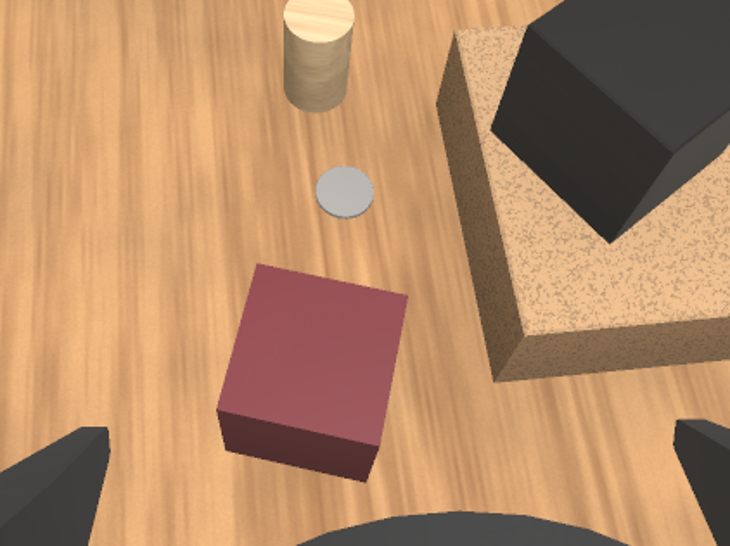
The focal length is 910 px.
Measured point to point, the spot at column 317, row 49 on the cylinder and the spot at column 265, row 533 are 6 inches apart.
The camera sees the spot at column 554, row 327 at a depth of 9 inches.
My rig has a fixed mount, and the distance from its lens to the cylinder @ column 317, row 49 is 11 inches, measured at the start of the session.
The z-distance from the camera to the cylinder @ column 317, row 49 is 11 inches.
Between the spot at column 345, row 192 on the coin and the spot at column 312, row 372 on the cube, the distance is 3 inches.
